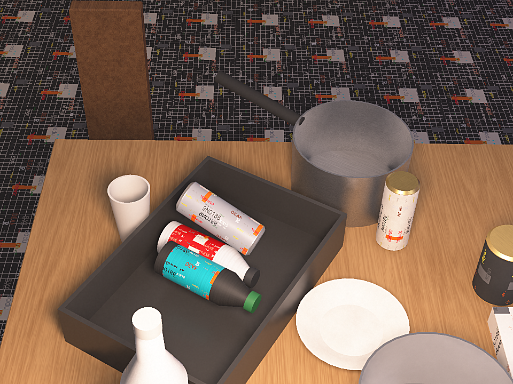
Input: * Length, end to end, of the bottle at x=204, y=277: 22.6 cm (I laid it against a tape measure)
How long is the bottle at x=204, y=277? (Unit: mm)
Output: 226 mm
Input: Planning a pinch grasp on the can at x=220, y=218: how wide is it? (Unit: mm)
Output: 70 mm
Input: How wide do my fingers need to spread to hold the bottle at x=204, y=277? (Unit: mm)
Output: 73 mm
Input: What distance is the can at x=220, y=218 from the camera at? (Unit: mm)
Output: 1669 mm
